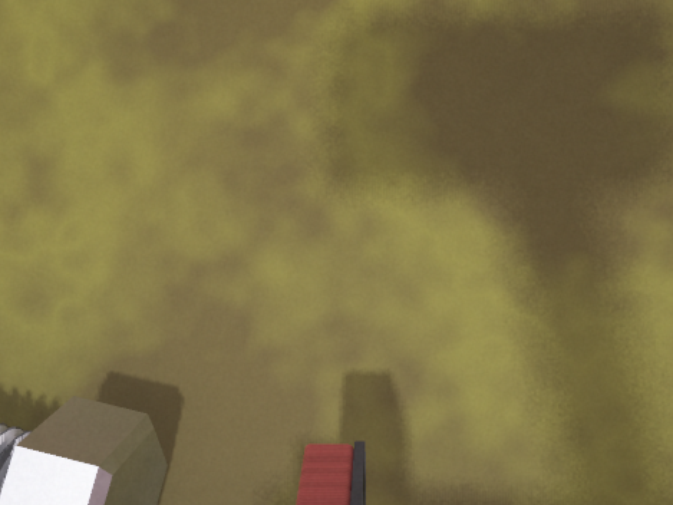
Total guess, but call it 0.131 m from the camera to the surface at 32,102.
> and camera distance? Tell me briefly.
The camera is 0.146 m from the surface at 32,102.
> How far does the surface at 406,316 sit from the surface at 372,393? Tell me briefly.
I get 0.014 m.
